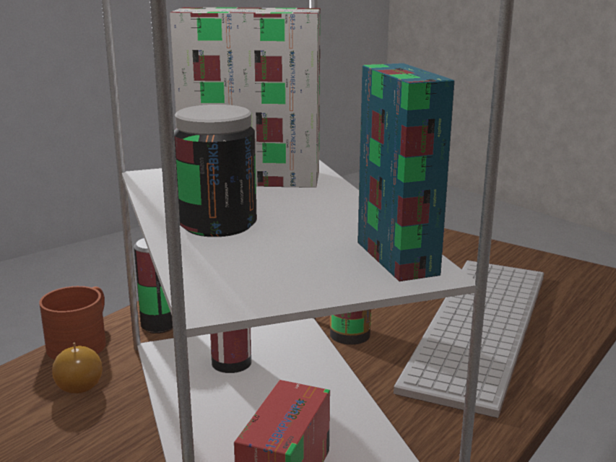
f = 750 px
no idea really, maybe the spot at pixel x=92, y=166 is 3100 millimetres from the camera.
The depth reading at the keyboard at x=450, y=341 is 1044 millimetres.
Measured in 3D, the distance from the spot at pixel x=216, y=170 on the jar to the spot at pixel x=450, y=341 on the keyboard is 480 millimetres.
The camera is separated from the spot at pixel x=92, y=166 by 3595 millimetres.
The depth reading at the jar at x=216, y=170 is 720 millimetres.
